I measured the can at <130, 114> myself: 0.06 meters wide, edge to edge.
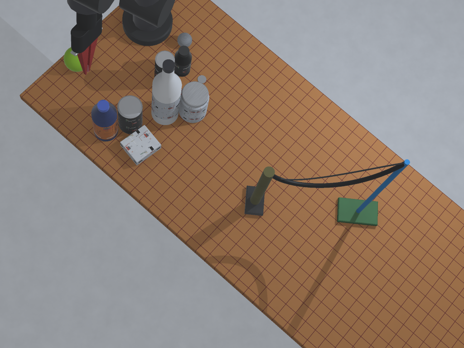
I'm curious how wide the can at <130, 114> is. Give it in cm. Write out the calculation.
Physical size = 6.0 cm (your figure)
There's nothing to calculate: the width is 6.0 cm.
